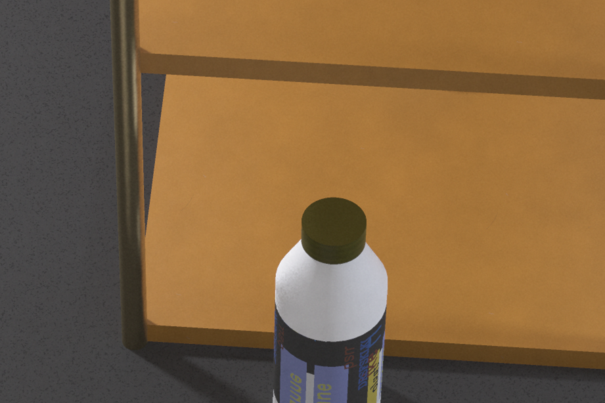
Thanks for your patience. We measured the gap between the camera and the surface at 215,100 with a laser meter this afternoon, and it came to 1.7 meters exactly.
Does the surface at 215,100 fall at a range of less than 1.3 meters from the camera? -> nope
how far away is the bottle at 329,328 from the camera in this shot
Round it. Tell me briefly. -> Depth: 1.5 meters.
